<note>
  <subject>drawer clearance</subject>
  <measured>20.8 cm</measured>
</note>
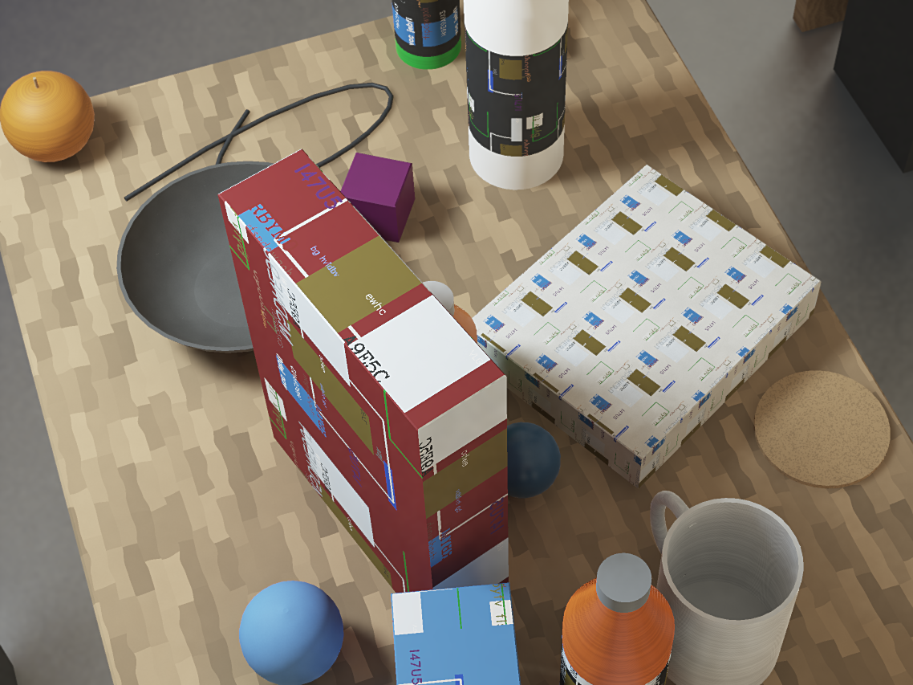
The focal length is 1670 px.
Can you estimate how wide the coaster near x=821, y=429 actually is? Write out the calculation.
Distance from the camera ≈ 119.8 cm
Endpoints: (756, 413), (888, 446)
Span in the image = √((888 − 756)² + (446 − 413)²) = 136 px
Real span = distance from the camera × span in the image / focal length = 119.8 × 136 / 1670 = 9.8 cm
